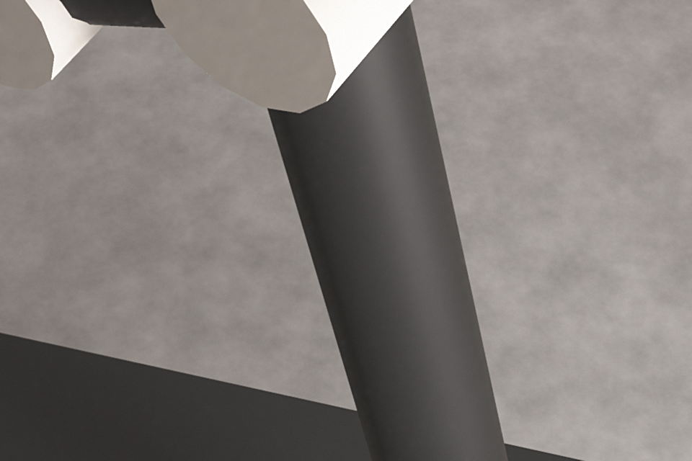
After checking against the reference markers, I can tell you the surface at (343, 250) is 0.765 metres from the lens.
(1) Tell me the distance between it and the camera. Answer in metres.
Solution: 0.765
